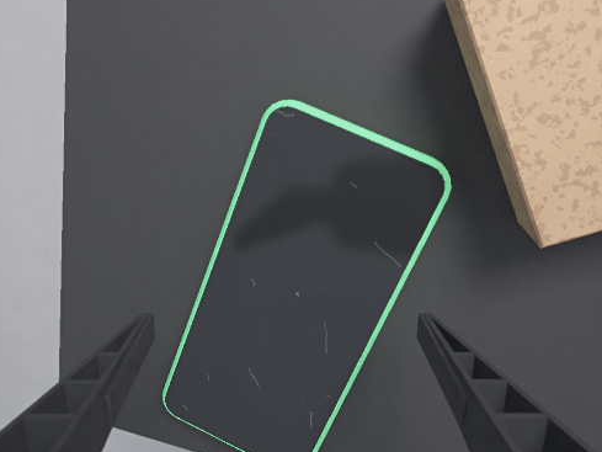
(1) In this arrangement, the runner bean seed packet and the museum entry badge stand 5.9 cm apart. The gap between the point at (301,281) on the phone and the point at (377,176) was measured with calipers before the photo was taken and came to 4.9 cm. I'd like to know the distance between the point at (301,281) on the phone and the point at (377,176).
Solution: 4.9 cm
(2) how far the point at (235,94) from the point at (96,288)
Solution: 10.7 cm
